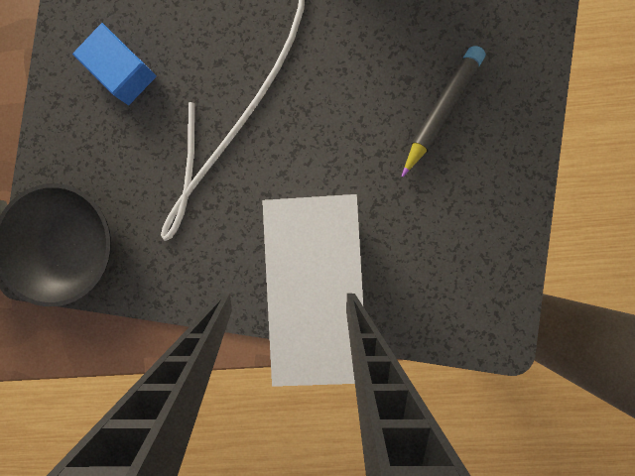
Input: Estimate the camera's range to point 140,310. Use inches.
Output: 9
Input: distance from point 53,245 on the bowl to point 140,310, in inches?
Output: 3
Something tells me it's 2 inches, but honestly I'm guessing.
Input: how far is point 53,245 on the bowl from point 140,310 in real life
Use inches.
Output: 3
